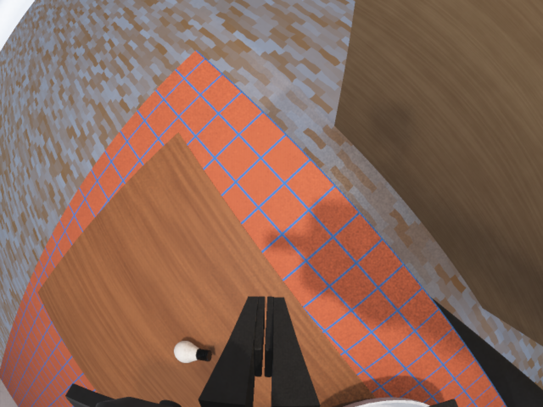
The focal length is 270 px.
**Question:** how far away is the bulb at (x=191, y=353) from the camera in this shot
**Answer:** approx. 8.4 in

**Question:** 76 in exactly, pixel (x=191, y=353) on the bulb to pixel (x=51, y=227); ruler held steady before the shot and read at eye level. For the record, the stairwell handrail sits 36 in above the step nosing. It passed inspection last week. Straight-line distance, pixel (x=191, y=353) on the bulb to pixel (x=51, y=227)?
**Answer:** 76 in

